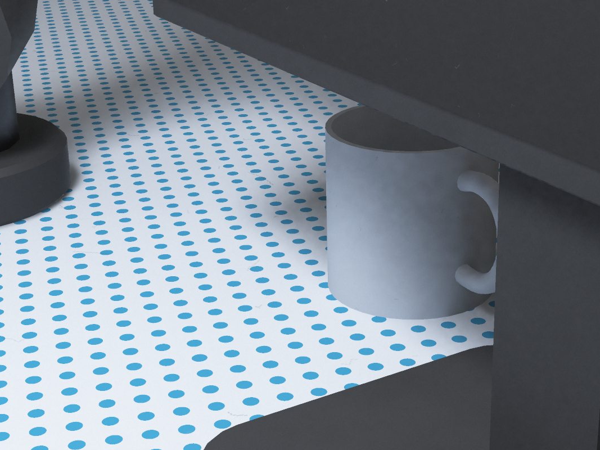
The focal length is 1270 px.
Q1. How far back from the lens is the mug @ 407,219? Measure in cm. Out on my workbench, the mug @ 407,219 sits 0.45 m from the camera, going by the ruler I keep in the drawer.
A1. 45 centimeters.

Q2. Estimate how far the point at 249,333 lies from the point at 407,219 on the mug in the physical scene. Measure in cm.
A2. 7 centimeters.

